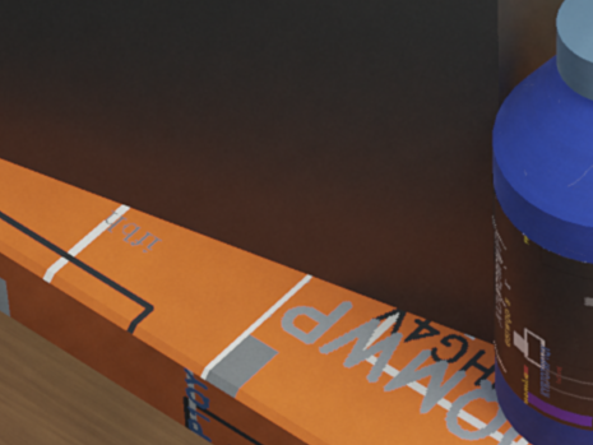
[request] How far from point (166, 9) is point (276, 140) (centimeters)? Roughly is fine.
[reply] The vector from point (276, 140) to point (166, 9) has a length of 5 cm.
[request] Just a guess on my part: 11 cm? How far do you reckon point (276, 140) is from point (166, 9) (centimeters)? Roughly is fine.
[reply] A string stretched from point (276, 140) to point (166, 9) would measure 5 cm.
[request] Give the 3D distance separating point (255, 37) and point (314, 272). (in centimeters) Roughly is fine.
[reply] Between point (255, 37) and point (314, 272), the distance is 8 cm.
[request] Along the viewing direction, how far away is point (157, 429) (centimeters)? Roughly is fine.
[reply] Seen from the camera, point (157, 429) lies at a depth of 231 cm.
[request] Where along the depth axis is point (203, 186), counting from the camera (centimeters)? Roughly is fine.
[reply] The camera sees point (203, 186) at a depth of 123 cm.
